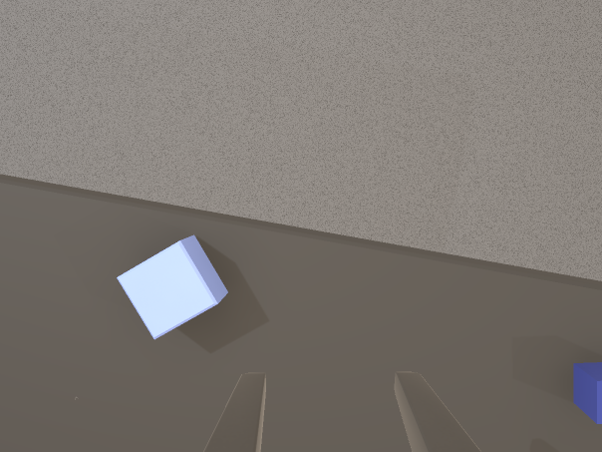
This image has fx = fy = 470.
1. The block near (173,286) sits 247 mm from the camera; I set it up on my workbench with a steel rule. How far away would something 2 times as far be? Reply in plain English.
It works out to 494 mm.
